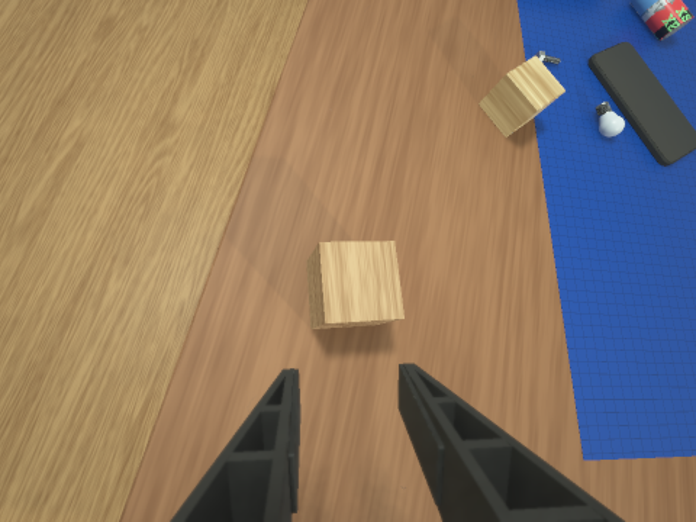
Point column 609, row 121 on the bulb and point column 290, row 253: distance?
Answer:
353 mm
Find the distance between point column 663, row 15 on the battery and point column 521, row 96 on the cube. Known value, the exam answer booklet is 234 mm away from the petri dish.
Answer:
278 mm
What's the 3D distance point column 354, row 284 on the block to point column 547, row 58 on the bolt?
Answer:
352 mm
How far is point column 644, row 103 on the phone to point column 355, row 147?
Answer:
339 mm
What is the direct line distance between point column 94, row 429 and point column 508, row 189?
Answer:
1040 mm
